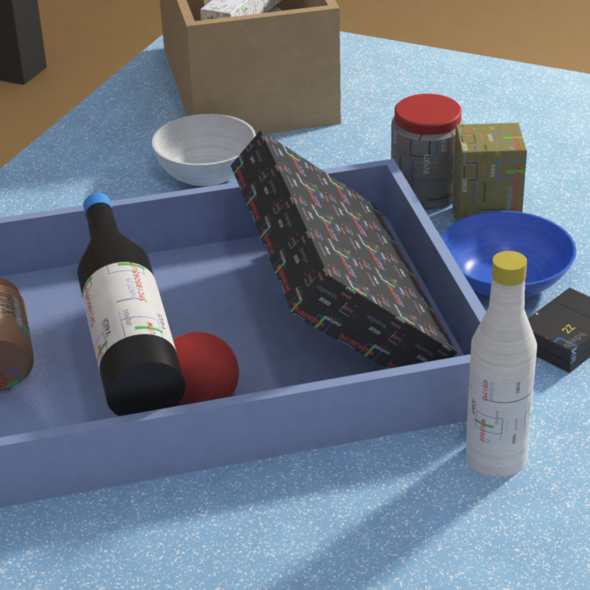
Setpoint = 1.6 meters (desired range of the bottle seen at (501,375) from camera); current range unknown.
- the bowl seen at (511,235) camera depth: 1.69 meters
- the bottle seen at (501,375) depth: 1.31 meters
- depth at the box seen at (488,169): 1.67 meters
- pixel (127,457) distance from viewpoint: 1.37 meters
